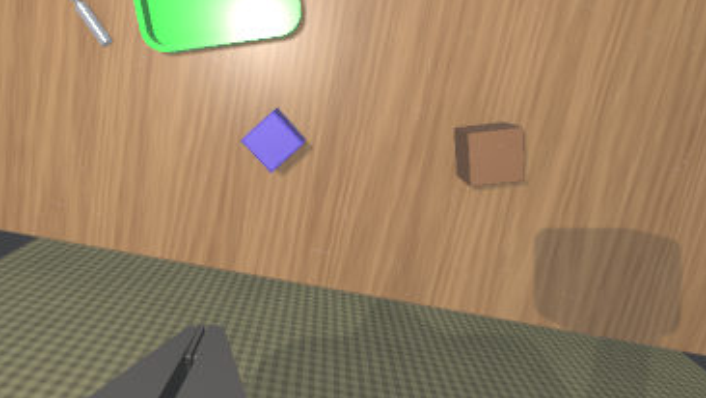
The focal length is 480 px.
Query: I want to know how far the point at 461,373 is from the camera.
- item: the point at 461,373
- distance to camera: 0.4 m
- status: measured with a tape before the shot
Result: 0.4 m, going by the figure you gave.
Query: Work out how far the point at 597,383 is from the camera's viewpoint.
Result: The camera is 0.433 m from the point at 597,383.
